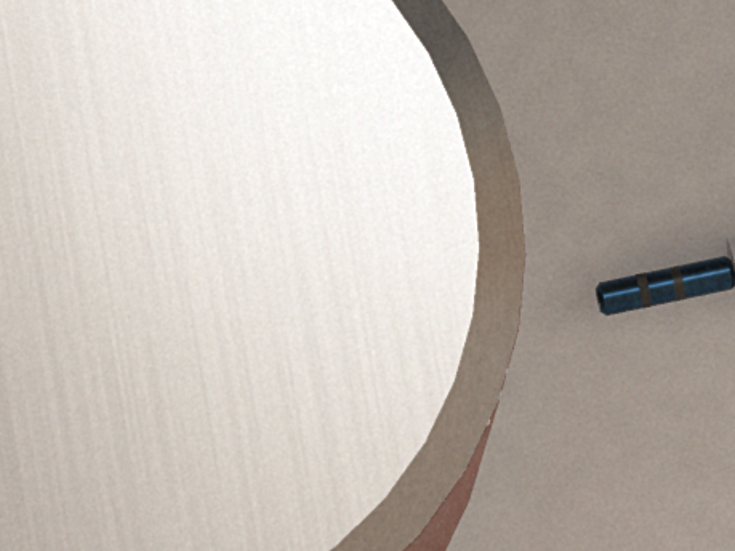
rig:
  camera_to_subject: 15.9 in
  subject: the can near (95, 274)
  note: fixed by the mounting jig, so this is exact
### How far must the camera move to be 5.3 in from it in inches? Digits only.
10.6

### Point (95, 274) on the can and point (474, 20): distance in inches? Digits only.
3.6

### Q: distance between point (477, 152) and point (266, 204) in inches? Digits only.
0.5

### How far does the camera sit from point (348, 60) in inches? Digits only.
16

